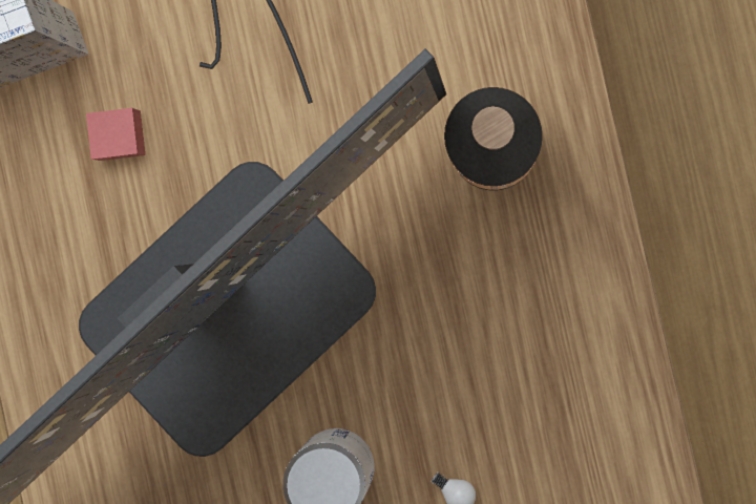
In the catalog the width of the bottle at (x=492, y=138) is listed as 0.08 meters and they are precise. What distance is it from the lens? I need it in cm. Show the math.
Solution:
True size = 8.0 cm (from the question)
Edge pixels: (458, 102), (528, 172)
Apparent size = √((528 - 458)² + (172 - 102)²) = 99 px
Focal length ≈ 1910 px
Distance = focal length × true size / apparent size = 1910 × 8.0 / 99 = 154.3 cm
